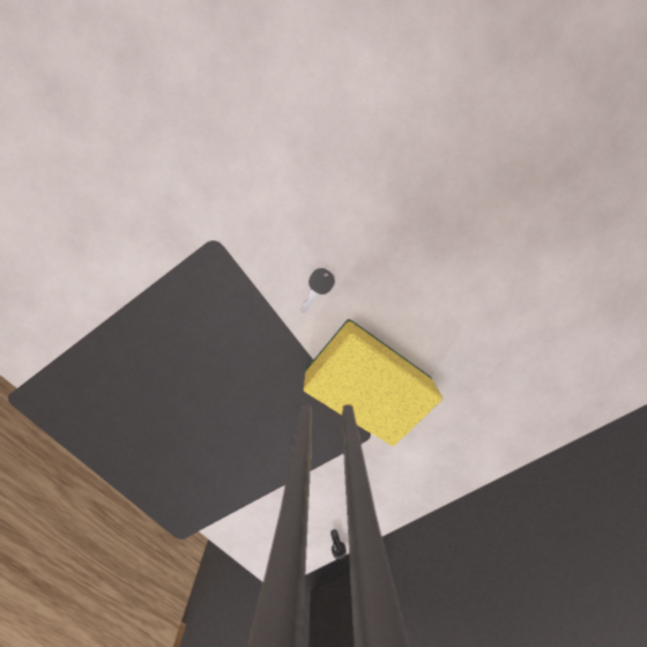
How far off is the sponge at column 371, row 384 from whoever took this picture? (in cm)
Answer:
30.3 cm
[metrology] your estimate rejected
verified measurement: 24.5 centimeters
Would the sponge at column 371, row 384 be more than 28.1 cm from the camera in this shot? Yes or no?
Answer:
no
